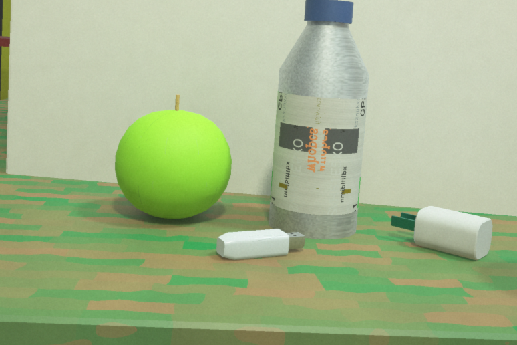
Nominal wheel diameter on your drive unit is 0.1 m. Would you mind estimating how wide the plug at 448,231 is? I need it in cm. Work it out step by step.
Depth ≈ 39.4 cm
Edges: (437, 249), (445, 209)
Size in pixels = √((445 - 437)² + (249 - 209)²) = 41 px
Focal length ≈ 670 px
Physical size = depth · size in pixels / focal length = 39.4 · 41 / 670 = 2.4 cm
